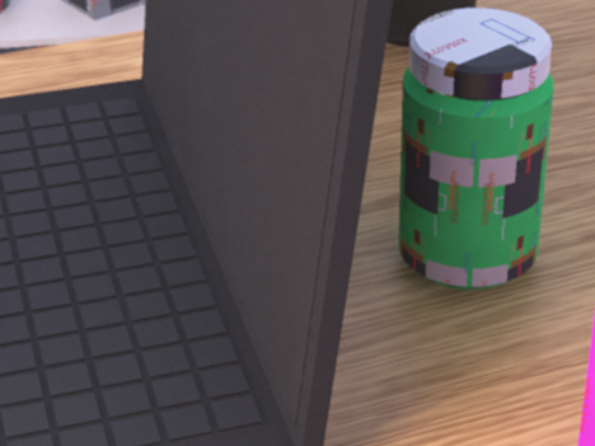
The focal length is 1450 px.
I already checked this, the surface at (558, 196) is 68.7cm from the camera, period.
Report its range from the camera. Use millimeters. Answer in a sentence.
The depth is 687 millimetres.
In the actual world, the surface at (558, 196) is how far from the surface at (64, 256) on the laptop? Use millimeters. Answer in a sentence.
I get 233 millimetres.
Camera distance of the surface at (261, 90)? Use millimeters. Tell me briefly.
Depth: 543 millimetres.
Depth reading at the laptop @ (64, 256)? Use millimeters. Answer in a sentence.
That's 631 millimetres.
